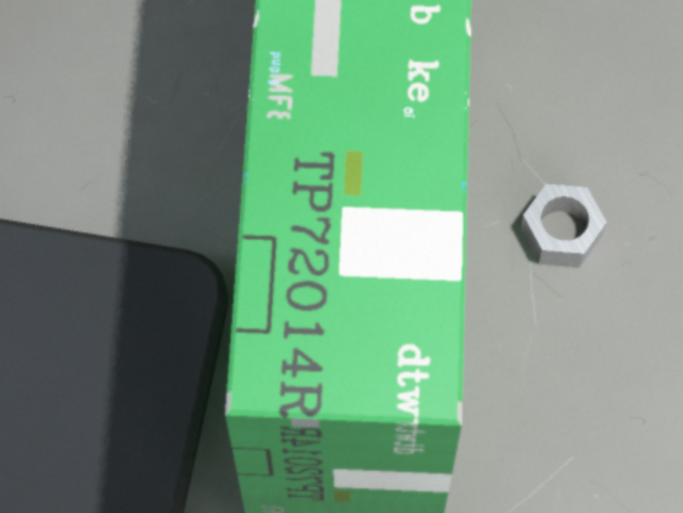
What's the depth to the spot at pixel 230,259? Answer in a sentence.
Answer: The range from the camera to the spot at pixel 230,259 is 16.6 inches.
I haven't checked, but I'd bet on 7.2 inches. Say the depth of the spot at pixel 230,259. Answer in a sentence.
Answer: The distance from the camera to the spot at pixel 230,259 is 16.6 inches.
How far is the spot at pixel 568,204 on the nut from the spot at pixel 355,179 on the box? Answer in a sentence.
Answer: The Euclidean distance from the spot at pixel 568,204 on the nut to the spot at pixel 355,179 on the box measures 4.1 inches.
